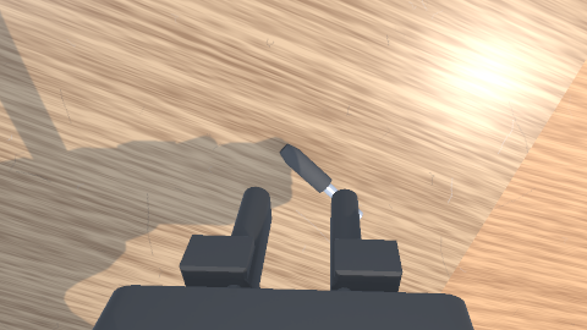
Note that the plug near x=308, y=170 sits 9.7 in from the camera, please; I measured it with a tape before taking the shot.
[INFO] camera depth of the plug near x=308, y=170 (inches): 9.7
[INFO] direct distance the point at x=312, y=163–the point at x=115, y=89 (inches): 5.4
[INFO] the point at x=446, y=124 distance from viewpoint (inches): 9.5
